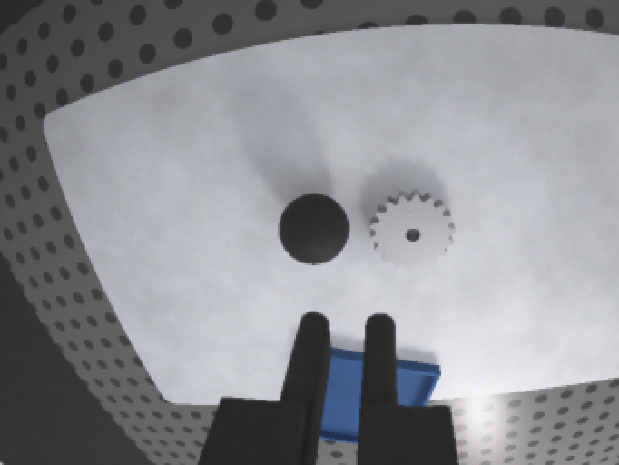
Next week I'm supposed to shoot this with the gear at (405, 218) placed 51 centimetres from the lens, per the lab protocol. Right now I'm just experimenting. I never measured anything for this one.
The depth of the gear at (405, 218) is 25 centimetres.
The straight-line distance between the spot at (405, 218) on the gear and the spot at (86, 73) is 24 centimetres.
